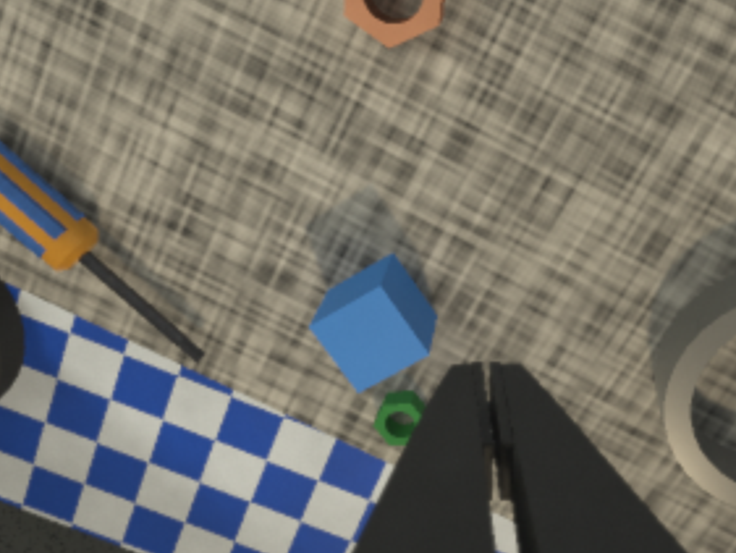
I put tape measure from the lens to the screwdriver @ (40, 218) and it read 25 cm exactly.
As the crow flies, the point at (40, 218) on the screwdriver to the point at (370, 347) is 10 cm.
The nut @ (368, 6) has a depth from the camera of 22 cm.
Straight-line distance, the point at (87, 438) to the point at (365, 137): 15 cm.
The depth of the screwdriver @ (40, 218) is 25 cm.
